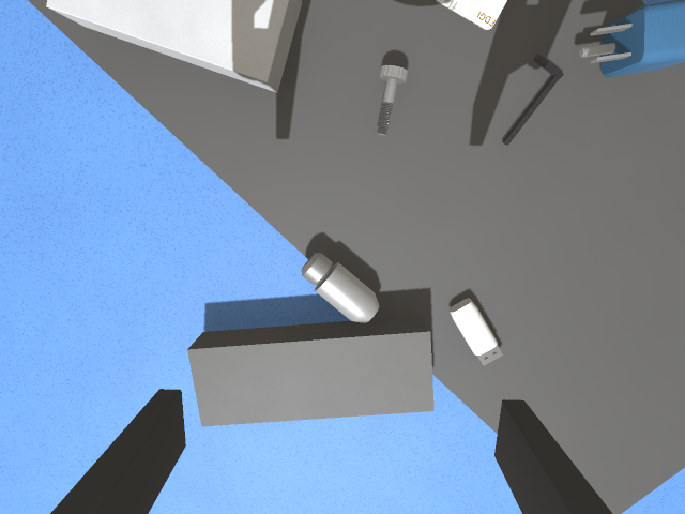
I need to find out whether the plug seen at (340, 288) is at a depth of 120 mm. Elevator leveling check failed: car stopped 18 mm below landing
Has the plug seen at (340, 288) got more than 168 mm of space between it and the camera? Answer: Yep
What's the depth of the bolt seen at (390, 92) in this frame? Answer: 216 mm
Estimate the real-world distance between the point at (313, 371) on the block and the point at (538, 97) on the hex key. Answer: 198 mm
